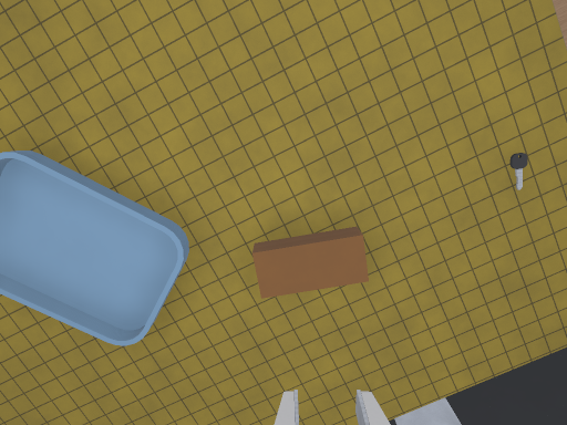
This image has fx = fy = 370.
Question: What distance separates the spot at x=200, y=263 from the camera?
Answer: 18.2 inches

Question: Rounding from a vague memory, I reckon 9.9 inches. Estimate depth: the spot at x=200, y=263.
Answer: 18.2 inches

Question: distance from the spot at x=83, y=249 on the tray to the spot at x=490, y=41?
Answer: 20.9 inches

